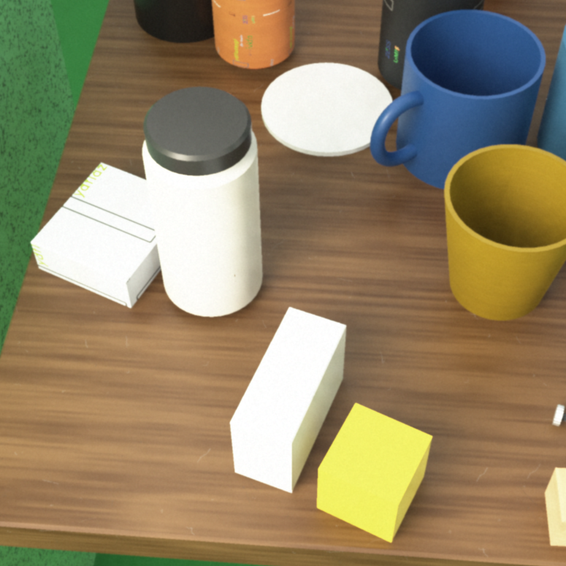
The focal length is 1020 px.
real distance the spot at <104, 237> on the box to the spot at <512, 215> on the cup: 25.7 cm
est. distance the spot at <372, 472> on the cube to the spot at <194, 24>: 41.7 cm
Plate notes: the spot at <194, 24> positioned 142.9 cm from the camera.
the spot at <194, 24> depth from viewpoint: 142.9 cm
